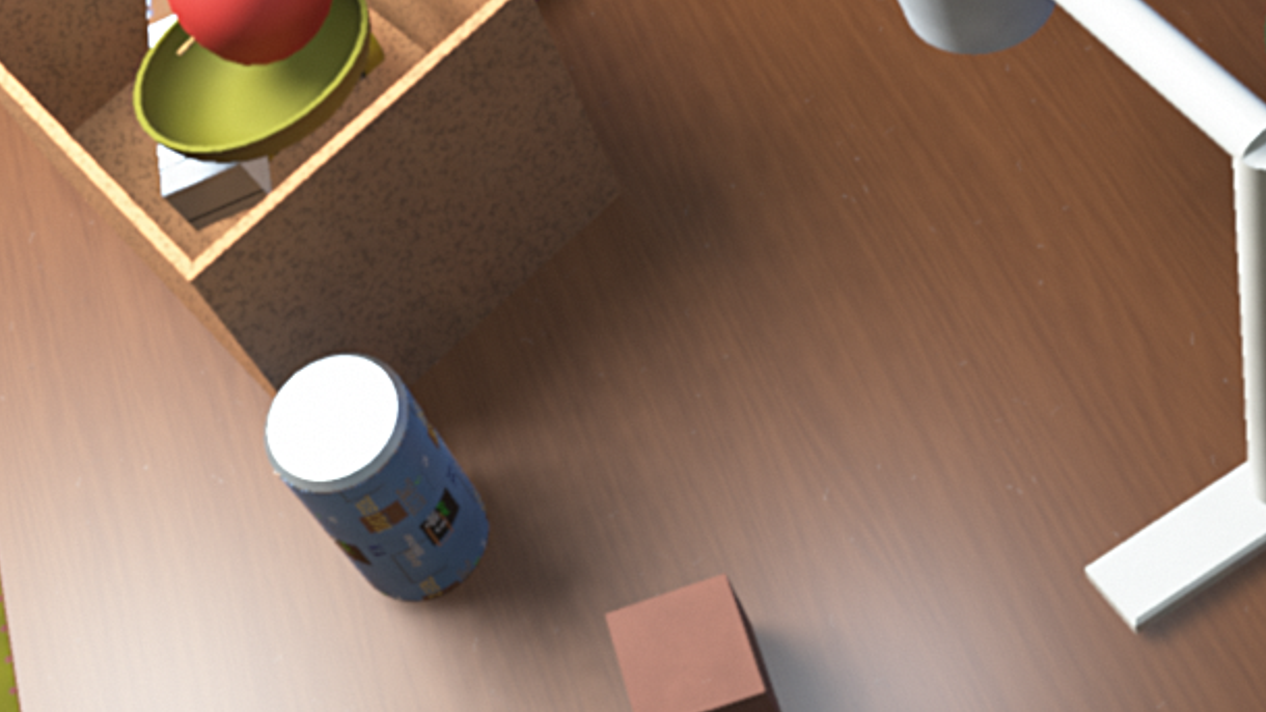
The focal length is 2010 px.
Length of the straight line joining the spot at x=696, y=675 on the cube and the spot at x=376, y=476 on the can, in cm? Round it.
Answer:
Around 15 centimetres
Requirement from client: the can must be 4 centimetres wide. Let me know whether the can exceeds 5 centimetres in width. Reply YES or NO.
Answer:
YES
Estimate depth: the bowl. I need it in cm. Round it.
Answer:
Around 100 centimetres
